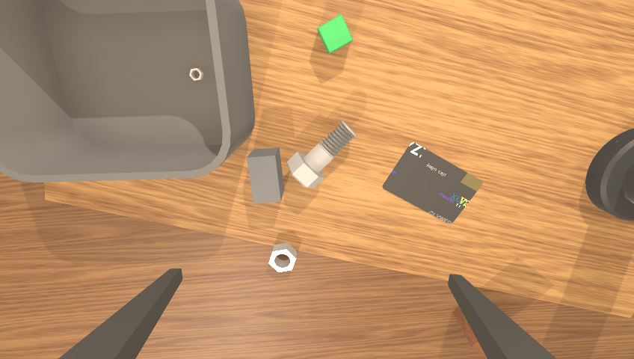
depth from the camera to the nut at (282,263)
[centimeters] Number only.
33.2
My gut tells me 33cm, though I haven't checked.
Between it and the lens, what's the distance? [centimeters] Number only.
33.2
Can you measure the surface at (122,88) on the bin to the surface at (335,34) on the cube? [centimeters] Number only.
19.4
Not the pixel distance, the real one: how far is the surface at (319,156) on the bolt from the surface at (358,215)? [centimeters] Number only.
8.4
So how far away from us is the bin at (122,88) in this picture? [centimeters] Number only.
27.7
